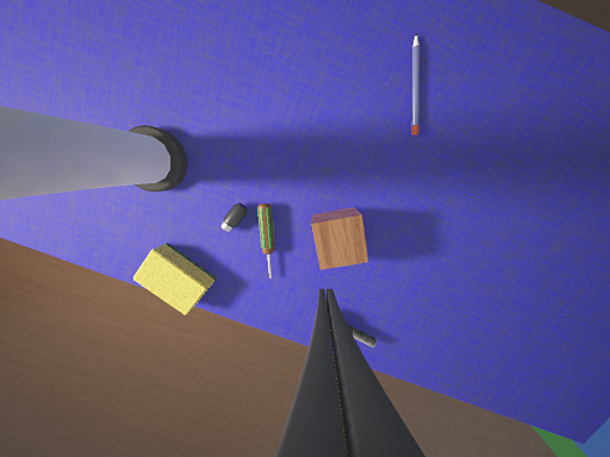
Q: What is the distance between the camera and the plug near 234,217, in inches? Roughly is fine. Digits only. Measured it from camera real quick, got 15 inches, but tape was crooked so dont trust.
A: 13
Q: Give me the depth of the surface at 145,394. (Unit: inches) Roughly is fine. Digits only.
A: 60
